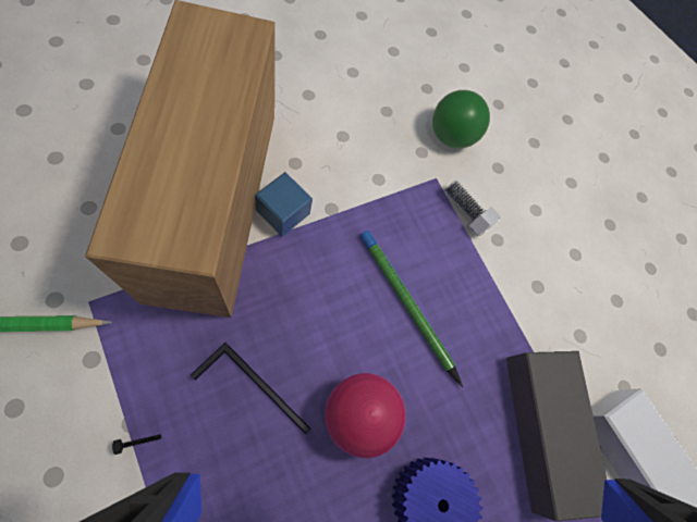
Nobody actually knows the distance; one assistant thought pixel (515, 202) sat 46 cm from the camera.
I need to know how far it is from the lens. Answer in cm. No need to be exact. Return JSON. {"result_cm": 32}
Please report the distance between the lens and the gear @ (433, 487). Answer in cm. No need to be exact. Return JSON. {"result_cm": 23}
